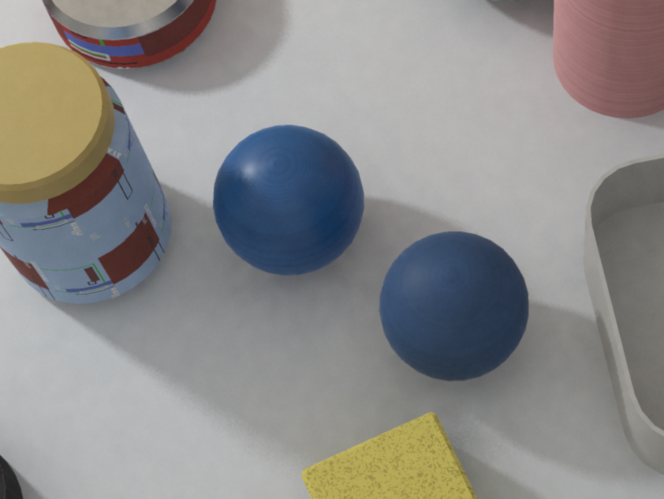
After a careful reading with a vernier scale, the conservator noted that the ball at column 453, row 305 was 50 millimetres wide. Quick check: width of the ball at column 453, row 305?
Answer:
50 millimetres
